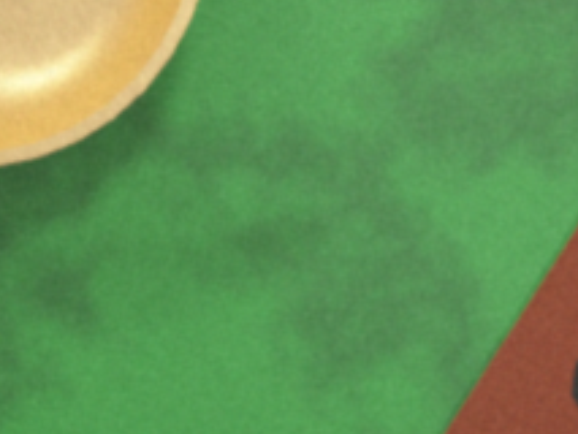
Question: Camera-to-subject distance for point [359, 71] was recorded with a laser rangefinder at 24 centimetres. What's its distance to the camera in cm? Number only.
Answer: 24

